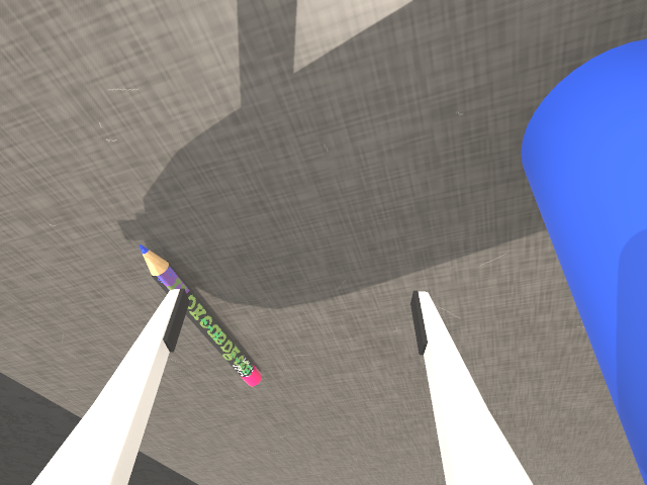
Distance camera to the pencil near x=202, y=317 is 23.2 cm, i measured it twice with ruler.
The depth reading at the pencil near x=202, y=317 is 23.2 cm.
